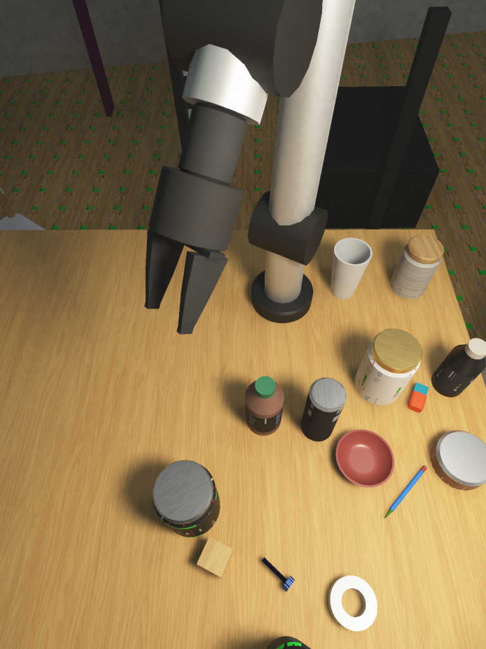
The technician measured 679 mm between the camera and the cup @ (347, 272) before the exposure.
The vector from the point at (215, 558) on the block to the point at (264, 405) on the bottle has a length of 187 mm.
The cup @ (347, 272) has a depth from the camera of 679 mm.
